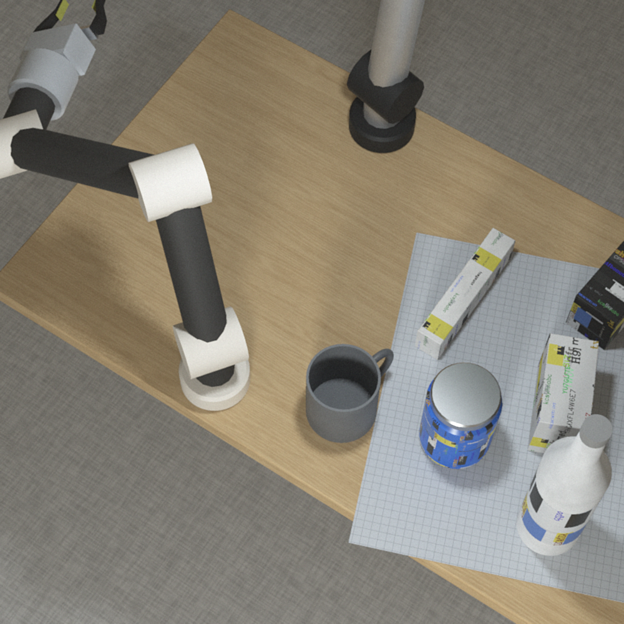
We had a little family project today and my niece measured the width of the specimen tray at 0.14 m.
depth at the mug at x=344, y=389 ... 1.7 m
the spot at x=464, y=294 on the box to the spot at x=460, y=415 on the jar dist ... 0.22 m
